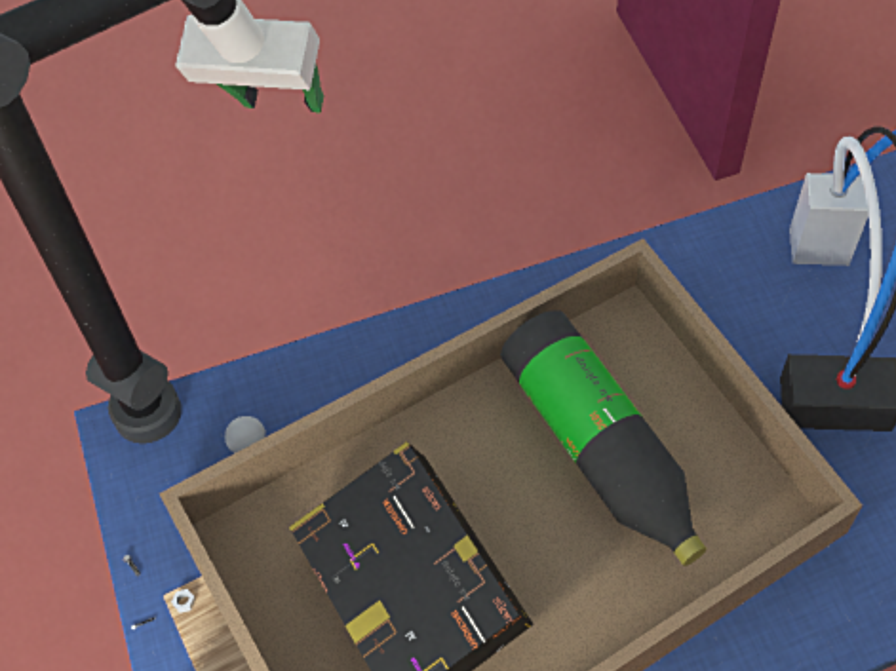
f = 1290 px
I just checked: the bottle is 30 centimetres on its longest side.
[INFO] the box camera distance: 119 centimetres
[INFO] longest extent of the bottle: 30 centimetres
